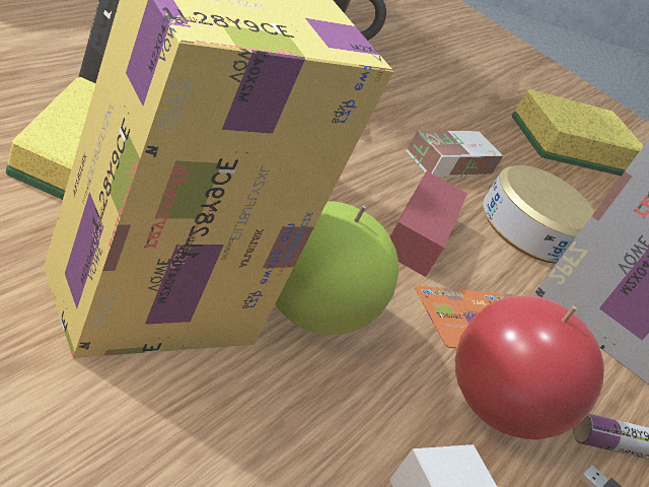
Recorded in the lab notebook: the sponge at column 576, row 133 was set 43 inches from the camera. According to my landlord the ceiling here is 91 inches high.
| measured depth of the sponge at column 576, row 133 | 43 inches. |
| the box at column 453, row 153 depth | 37 inches. |
